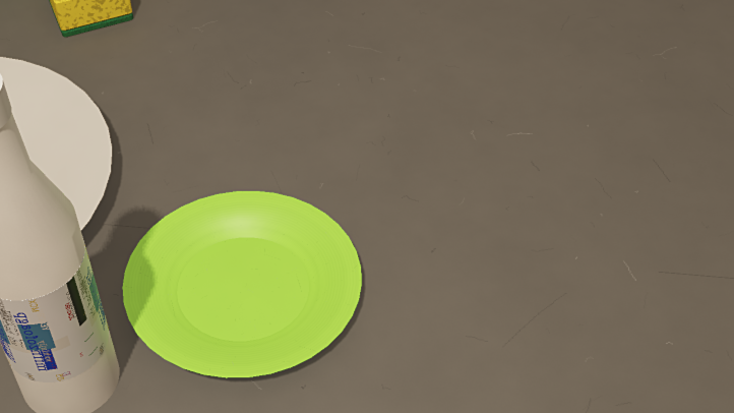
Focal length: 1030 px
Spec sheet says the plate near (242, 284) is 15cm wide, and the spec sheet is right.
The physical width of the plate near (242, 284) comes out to 15cm.
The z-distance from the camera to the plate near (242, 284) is 65.8cm.
